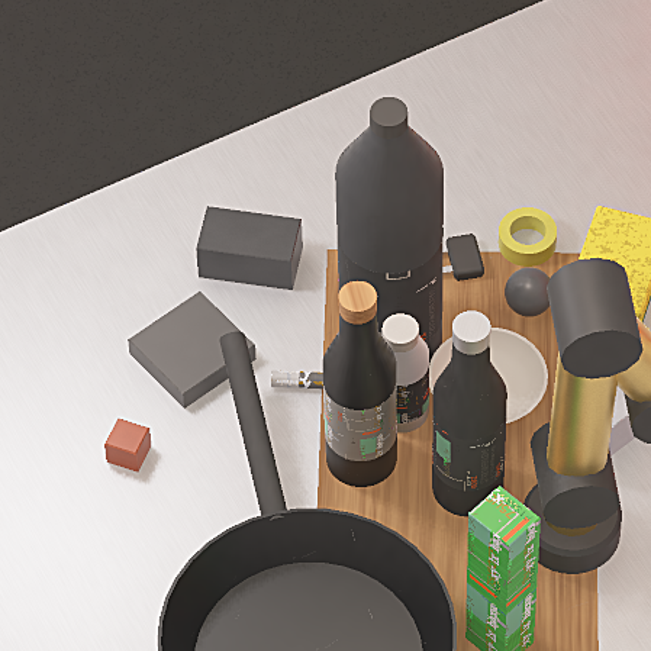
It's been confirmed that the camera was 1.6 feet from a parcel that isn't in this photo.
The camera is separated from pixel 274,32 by 13.9 feet.
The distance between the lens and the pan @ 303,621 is 9.2 feet.
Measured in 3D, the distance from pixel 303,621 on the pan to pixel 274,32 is 5.1 feet.
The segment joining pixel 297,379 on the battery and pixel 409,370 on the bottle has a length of 0.4 feet.
